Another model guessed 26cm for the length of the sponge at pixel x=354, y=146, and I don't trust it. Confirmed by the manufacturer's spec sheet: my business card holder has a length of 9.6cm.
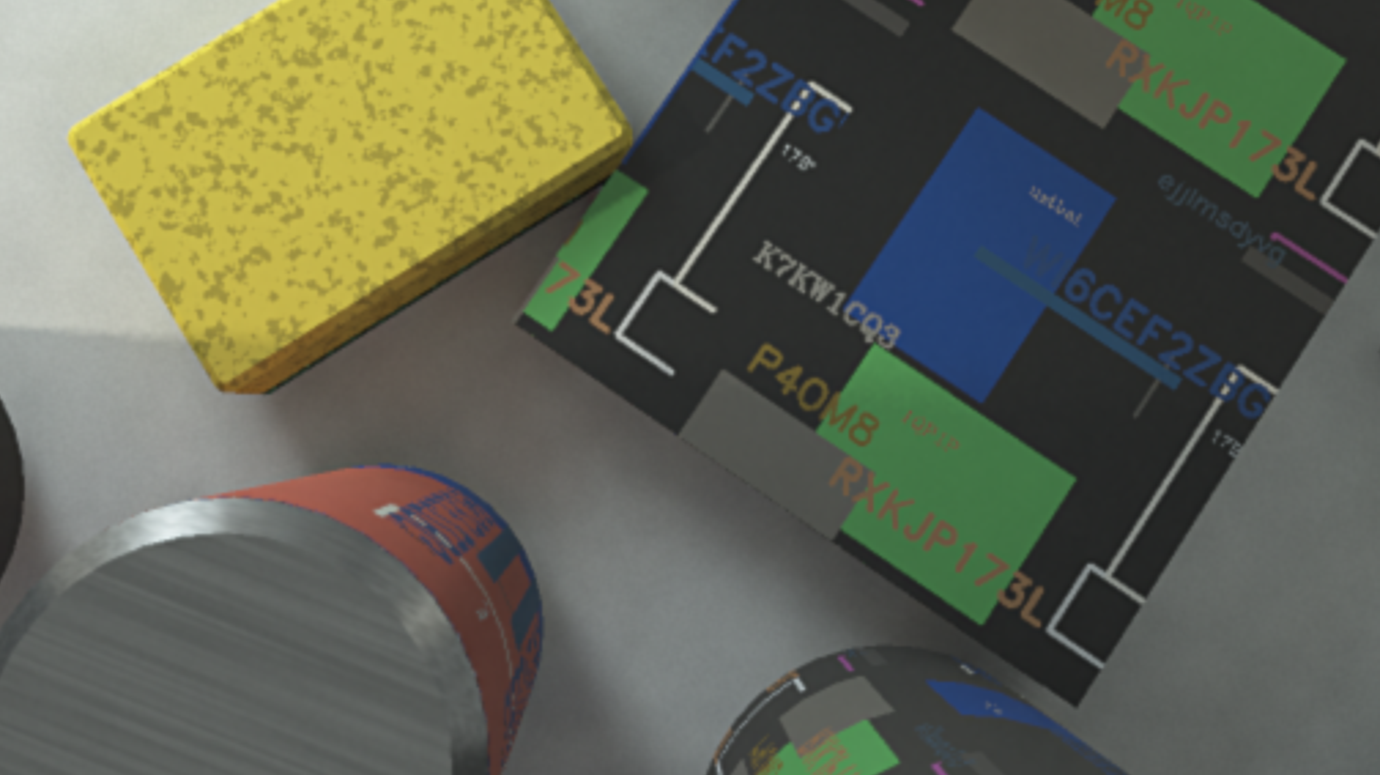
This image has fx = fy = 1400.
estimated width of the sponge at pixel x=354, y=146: 6.3cm.
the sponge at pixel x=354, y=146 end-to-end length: 9.3cm.
